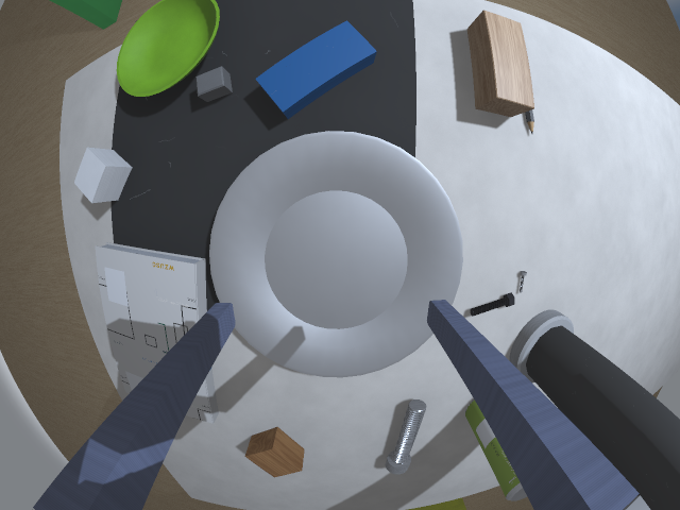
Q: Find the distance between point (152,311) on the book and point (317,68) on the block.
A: 258 millimeters
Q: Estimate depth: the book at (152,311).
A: 216 millimeters
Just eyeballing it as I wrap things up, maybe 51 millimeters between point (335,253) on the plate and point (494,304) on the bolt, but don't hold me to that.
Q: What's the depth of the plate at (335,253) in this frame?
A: 220 millimeters
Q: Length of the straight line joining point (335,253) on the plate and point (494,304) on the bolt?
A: 158 millimeters
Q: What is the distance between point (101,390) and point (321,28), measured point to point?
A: 2344 millimeters
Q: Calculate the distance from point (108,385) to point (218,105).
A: 2081 millimeters
